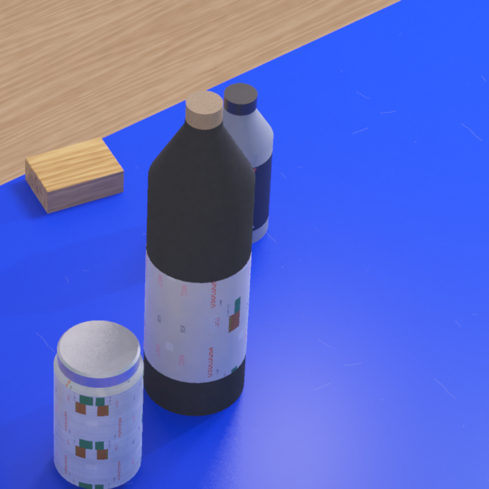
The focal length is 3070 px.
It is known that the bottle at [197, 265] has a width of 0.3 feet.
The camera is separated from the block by 9.8 feet.
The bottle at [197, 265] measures 0.3 feet across.
